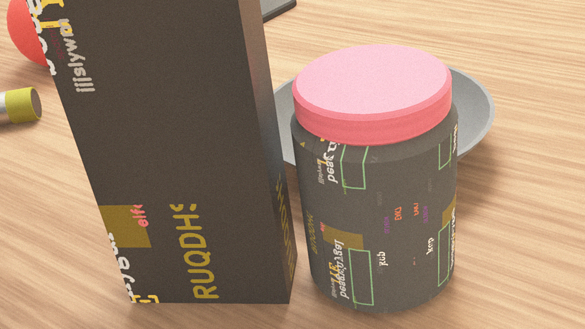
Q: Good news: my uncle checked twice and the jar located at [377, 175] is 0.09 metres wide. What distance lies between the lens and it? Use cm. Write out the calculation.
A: Actual size = 9.0 cm (your figure)
Endpoints: (297, 178), (456, 178)
Apparent size = 456 - 297 = 159 px
Focal length: about 670 px
Distance from the camera = focal length * actual size / apparent size = 670 * 9.0 / 159 = 37.9 cm
